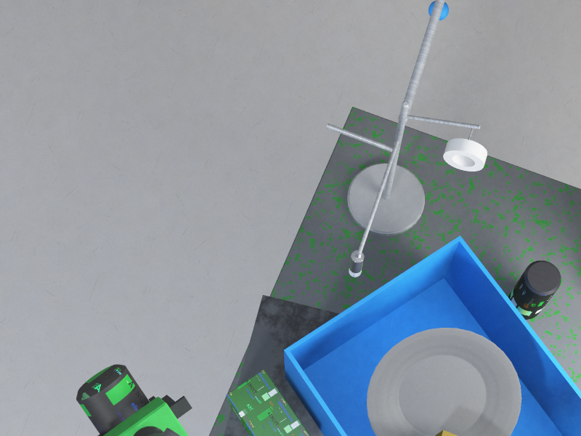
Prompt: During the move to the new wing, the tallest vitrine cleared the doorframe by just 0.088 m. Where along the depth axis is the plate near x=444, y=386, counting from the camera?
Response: 1.4 m

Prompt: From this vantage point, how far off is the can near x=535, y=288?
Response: 1.48 m

